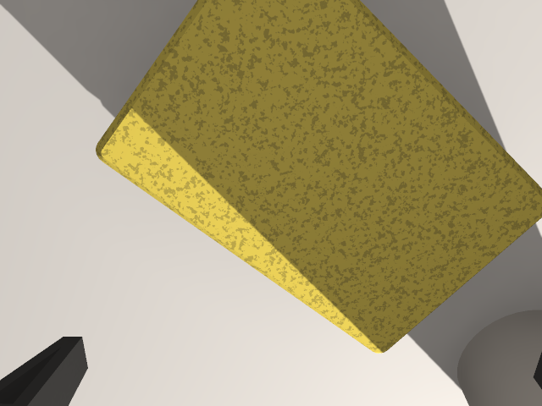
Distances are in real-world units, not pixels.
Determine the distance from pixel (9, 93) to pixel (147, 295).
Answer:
about 8 cm
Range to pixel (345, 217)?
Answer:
about 10.3 cm
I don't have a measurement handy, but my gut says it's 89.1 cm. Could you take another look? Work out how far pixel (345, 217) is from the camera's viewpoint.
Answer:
about 10.3 cm
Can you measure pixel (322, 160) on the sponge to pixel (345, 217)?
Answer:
about 1.7 cm
